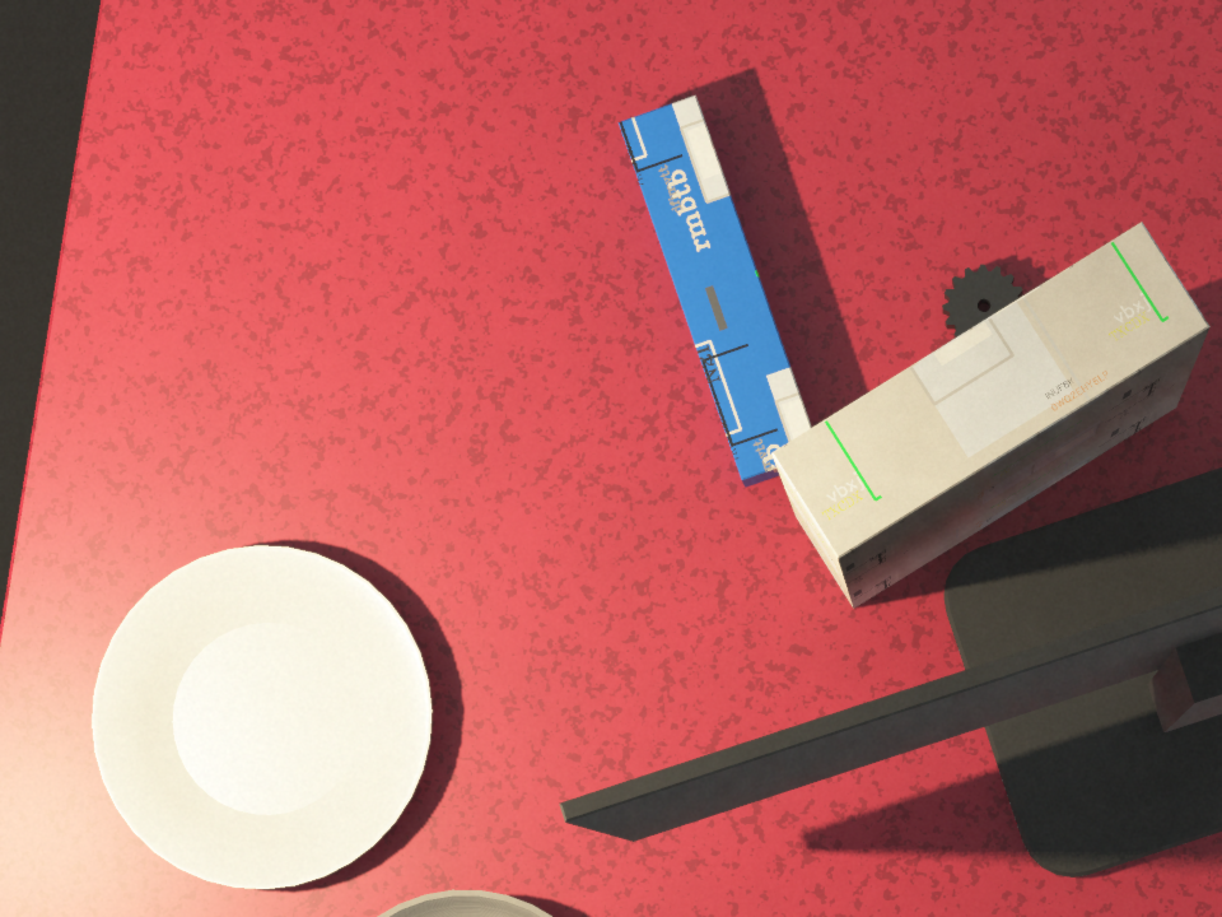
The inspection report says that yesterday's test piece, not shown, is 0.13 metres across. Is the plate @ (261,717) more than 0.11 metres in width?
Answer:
Yep.
